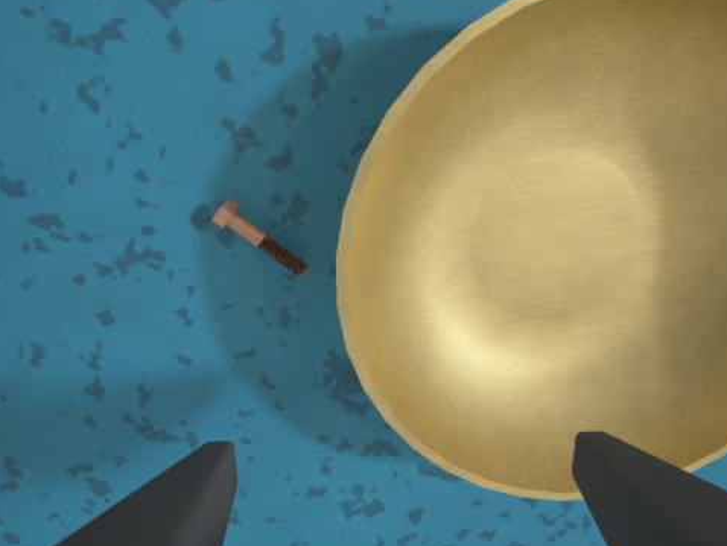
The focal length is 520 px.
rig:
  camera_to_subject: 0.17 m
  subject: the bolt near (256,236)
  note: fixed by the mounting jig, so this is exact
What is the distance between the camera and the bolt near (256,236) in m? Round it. 0.17 m
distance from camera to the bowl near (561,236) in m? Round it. 0.18 m
